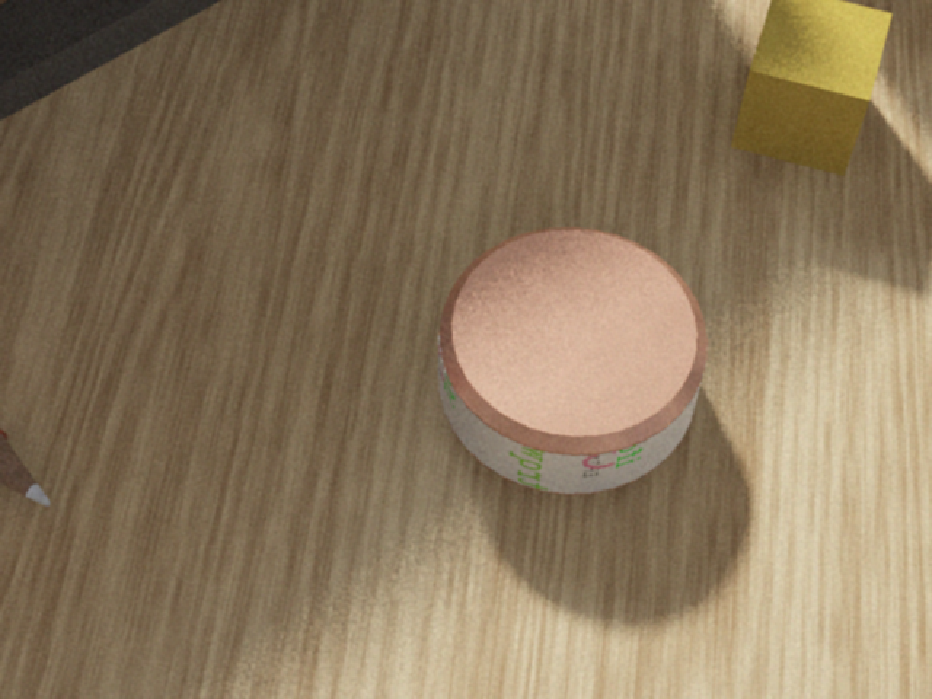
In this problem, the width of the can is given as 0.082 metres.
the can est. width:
0.082 metres
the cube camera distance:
0.571 metres
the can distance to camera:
0.519 metres
